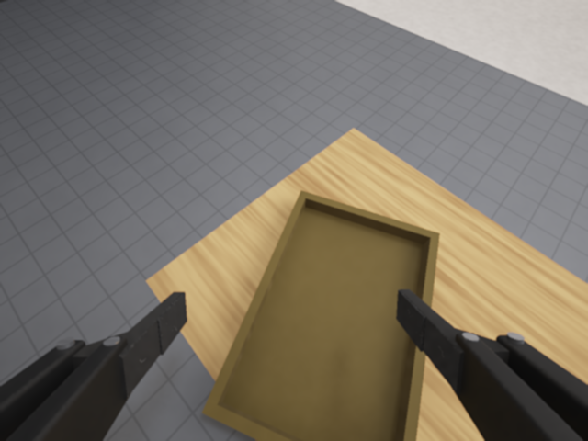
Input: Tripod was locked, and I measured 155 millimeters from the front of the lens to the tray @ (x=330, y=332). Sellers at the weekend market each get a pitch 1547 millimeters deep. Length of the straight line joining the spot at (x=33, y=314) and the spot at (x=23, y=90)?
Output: 242 millimeters.
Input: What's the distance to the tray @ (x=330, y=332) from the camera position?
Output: 155 millimeters.
